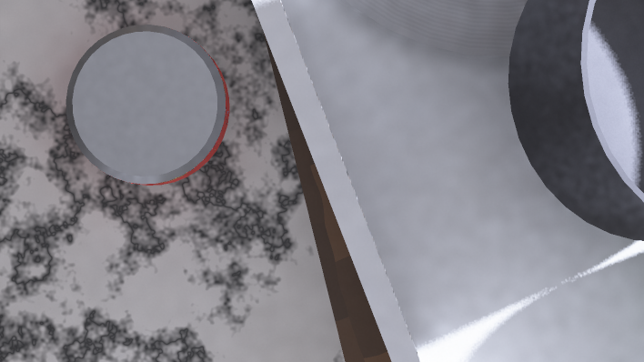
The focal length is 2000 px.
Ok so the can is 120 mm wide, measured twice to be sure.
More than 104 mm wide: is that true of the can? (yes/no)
Yes
